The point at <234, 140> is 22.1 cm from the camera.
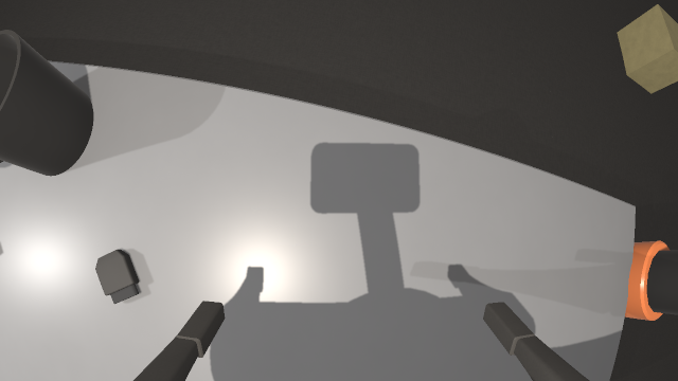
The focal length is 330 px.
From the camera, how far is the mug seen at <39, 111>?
Approx. 14.3 cm.
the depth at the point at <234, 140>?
22.1 cm.
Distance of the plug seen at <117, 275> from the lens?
Approx. 18.5 cm.
